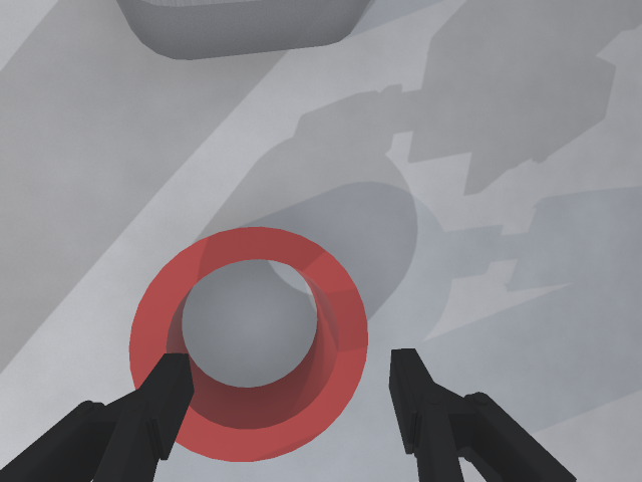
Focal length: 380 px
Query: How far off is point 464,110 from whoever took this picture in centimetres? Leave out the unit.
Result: 24.4
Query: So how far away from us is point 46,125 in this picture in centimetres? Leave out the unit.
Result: 19.2
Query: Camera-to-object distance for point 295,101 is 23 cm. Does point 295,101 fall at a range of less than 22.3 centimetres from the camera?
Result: Nope
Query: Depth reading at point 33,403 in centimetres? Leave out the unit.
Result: 20.1
